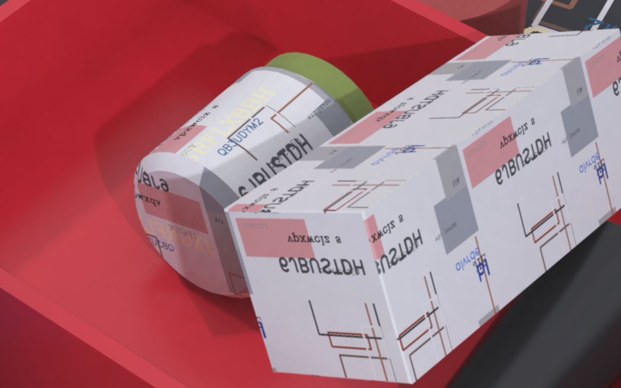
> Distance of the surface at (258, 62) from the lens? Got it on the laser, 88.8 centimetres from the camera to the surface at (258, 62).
88.8 centimetres
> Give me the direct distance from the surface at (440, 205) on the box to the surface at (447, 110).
5.8 centimetres
